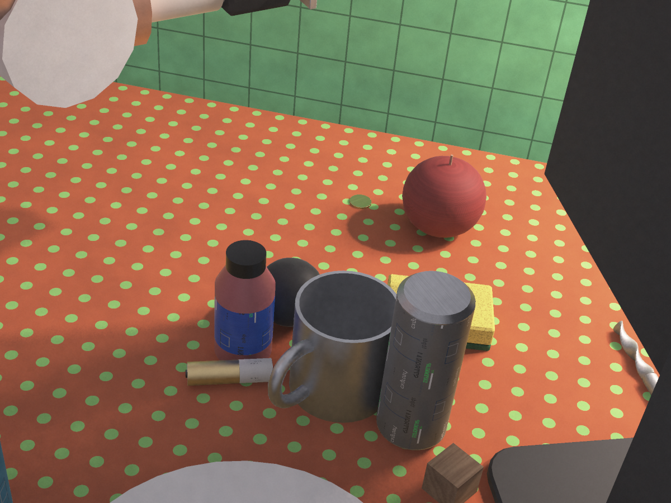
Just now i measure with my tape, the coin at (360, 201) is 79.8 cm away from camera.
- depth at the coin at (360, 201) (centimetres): 79.8
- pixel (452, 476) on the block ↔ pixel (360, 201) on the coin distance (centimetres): 30.1
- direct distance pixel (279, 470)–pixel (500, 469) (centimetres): 13.5
